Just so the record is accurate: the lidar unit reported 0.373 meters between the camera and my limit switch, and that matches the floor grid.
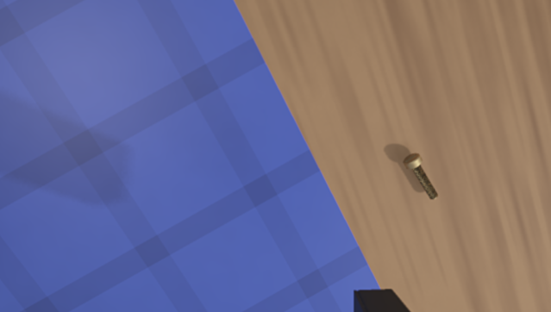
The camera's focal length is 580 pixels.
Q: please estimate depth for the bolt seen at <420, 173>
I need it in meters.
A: Its depth is about 0.185 meters.
